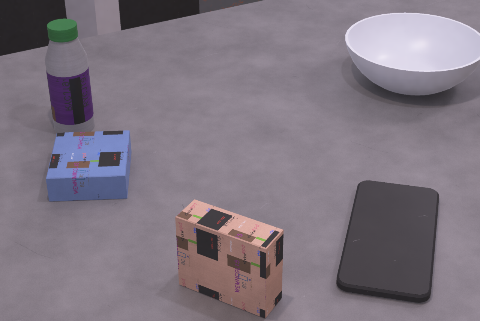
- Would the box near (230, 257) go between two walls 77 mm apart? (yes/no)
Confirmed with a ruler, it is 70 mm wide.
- yes
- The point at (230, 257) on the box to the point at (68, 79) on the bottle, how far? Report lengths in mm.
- 248 mm
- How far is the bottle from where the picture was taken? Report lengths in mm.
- 696 mm
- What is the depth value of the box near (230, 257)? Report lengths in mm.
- 527 mm
